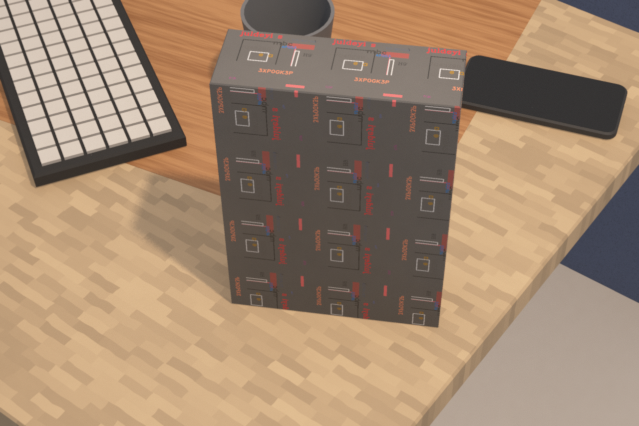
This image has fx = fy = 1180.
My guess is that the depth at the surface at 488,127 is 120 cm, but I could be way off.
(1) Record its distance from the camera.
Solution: about 101.9 cm
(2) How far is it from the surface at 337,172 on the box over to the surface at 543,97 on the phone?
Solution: about 33.1 cm
